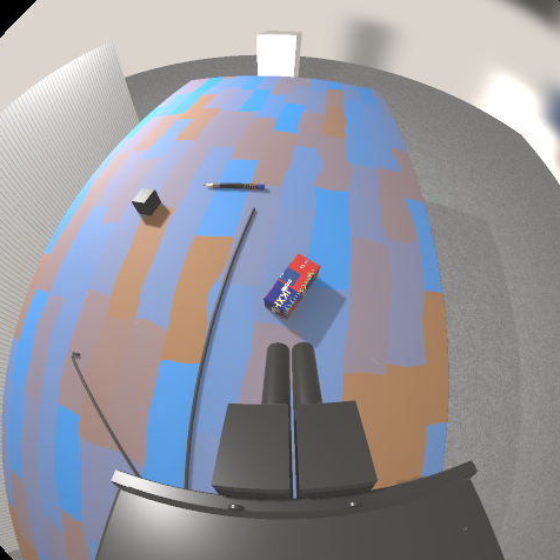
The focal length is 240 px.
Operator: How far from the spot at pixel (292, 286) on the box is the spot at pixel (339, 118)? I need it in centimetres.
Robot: 42.8 centimetres.
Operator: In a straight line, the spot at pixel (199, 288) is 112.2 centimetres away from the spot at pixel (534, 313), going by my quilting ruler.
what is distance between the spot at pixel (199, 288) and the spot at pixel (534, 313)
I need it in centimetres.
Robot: 112.2 centimetres.
